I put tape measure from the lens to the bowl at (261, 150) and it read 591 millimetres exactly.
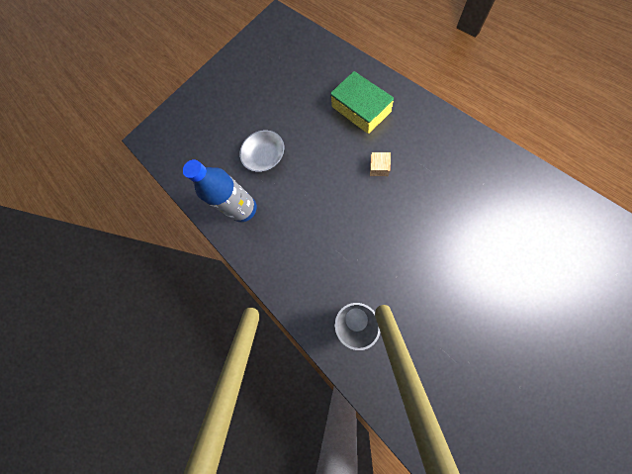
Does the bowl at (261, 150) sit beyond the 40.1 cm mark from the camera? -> Yes.
